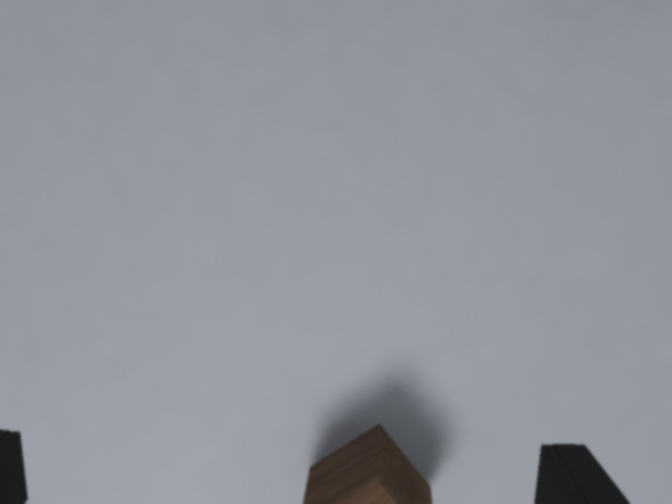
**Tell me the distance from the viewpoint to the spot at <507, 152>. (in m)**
0.259 meters

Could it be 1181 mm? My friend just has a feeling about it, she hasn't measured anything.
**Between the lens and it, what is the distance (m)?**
0.259 meters

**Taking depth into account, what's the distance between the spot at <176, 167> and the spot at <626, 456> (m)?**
0.25 meters

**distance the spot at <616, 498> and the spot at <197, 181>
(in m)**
0.213 meters

